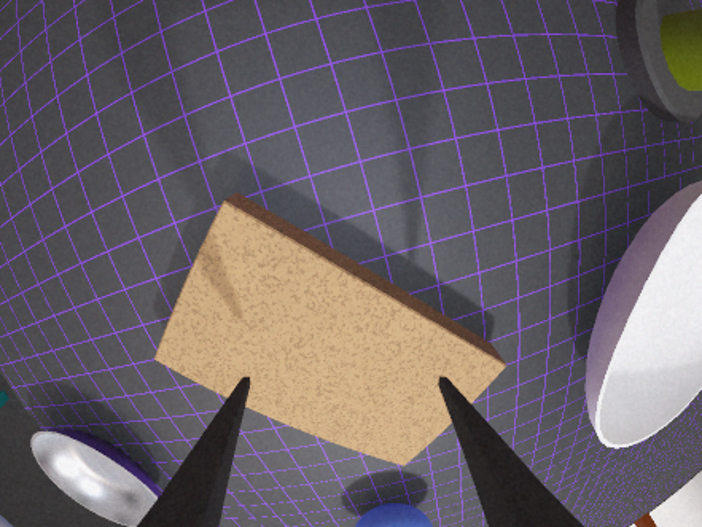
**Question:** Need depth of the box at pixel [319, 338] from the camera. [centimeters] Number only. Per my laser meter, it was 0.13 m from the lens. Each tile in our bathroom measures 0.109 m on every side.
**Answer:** 13

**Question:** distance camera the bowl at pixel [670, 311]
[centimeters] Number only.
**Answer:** 16.9

